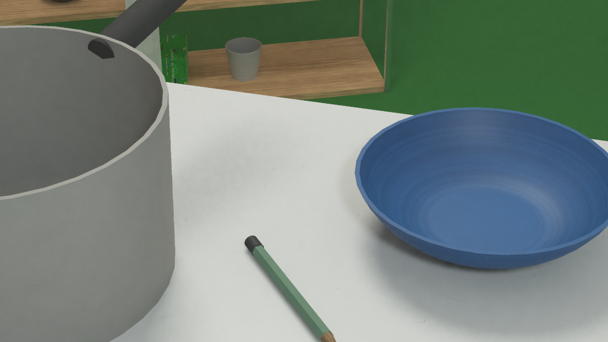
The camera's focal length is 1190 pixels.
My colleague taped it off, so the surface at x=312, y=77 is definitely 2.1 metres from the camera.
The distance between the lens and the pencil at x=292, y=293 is 0.523 metres.
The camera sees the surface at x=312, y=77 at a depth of 2.1 metres.
